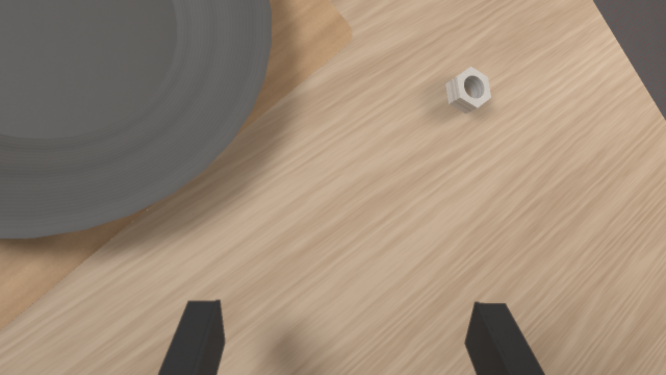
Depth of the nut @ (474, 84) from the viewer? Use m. 0.22 m.
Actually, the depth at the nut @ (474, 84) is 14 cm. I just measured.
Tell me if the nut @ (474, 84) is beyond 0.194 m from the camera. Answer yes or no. No.
